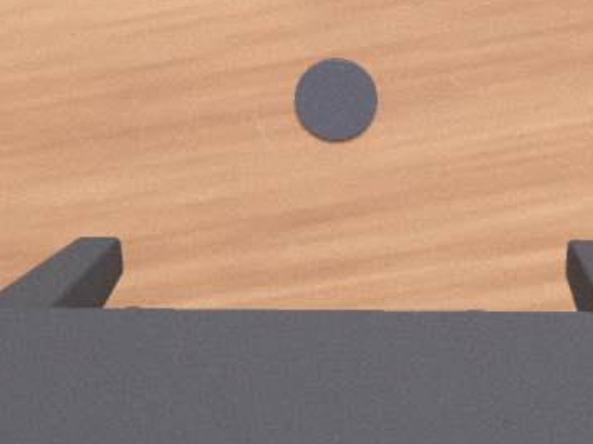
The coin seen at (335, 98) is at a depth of 255mm.
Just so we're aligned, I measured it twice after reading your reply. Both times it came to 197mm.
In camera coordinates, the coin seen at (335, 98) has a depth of 197mm.
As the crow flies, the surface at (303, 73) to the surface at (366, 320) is 140mm.
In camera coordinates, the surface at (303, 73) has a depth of 195mm.
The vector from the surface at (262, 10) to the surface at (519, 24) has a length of 57mm.
